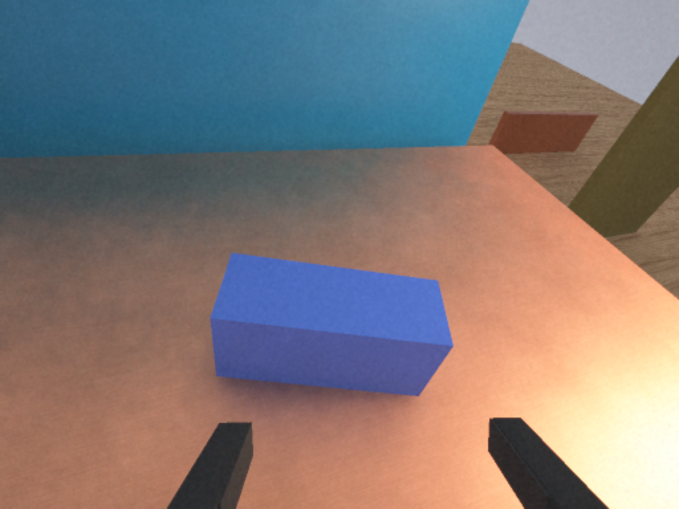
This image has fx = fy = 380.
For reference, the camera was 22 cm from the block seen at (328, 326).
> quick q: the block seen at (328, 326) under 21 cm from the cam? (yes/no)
no
